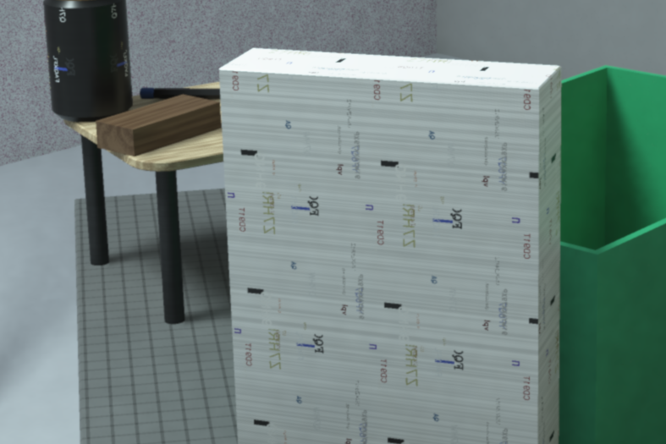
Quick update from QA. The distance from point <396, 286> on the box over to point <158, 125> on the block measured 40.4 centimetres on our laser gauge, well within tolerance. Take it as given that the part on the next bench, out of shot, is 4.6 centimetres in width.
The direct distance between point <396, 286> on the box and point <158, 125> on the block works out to 40.4 centimetres.
